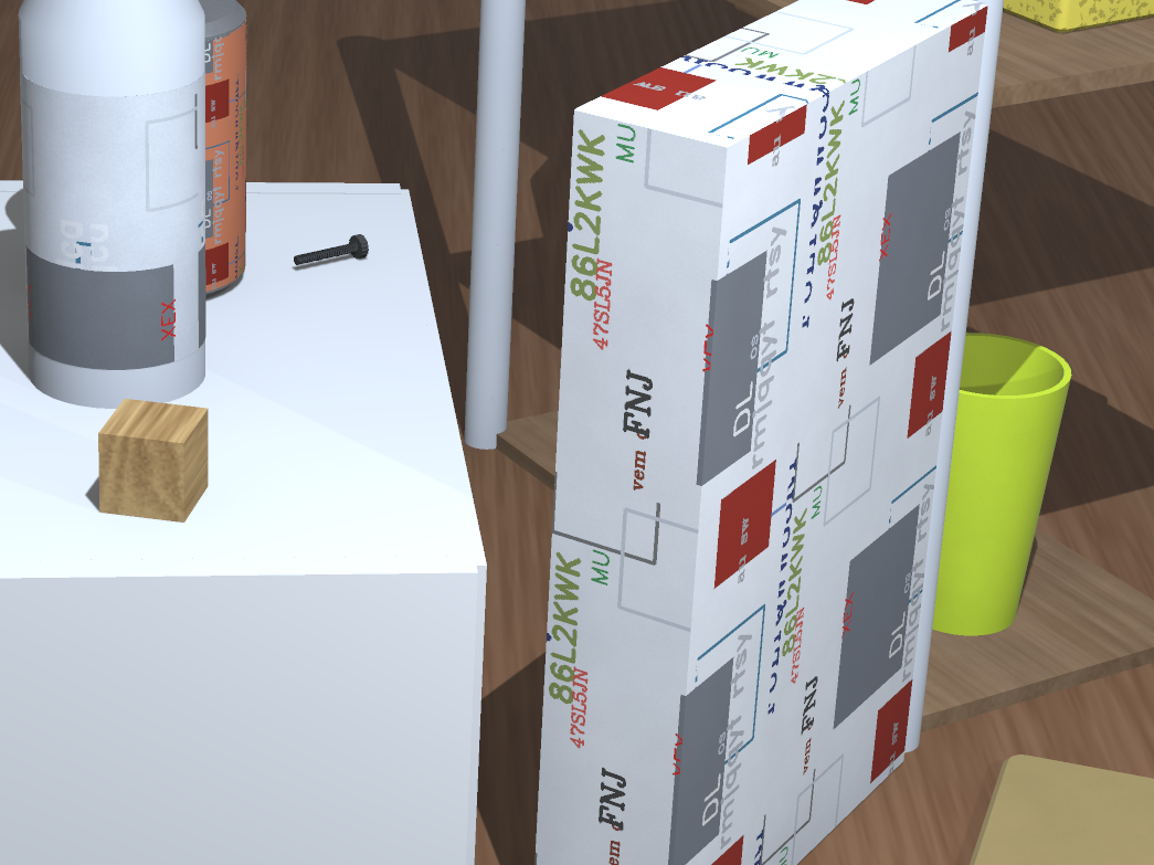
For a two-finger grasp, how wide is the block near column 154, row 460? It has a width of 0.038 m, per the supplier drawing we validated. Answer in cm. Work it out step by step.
True size = 3.8 cm (as stated)
No estimate is needed, so the answer is 3.8 cm.
